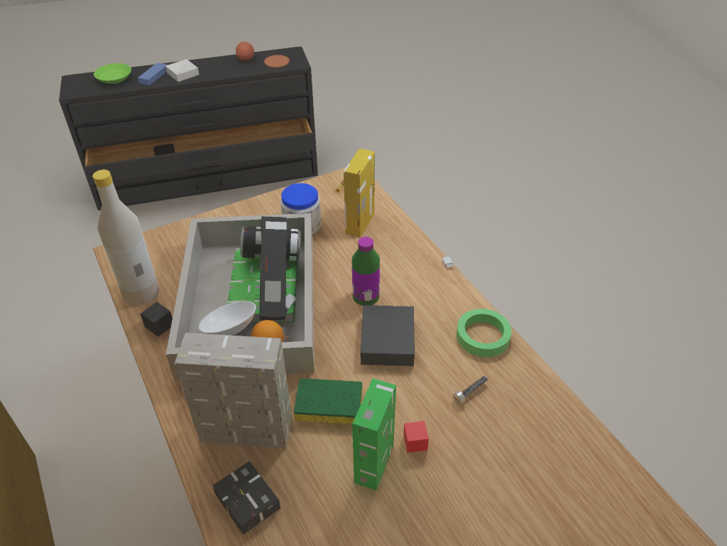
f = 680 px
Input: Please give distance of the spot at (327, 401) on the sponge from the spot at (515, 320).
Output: 1152 millimeters
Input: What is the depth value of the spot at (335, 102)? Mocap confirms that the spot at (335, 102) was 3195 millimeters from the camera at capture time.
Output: 3195 millimeters
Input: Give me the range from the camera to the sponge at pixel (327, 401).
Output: 1186 millimeters
